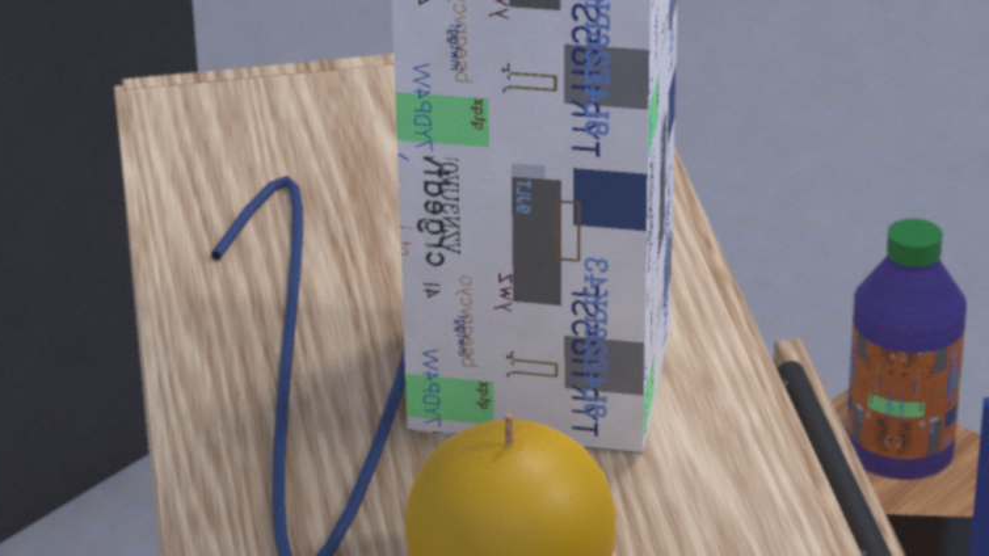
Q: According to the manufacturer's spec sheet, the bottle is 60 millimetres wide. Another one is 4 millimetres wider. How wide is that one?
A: 64 millimetres
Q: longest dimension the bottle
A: about 153 millimetres
